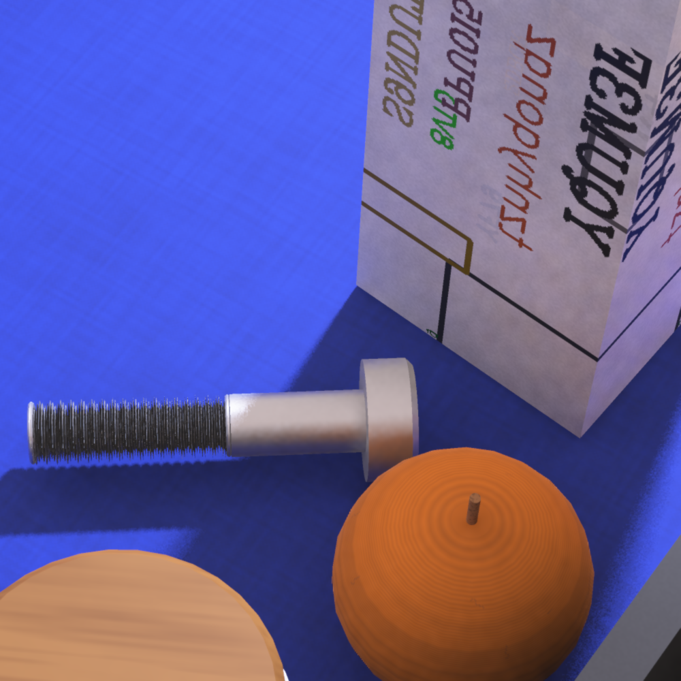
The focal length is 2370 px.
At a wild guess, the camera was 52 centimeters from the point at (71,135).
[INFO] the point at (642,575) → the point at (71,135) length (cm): 19.9
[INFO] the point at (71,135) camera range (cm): 65
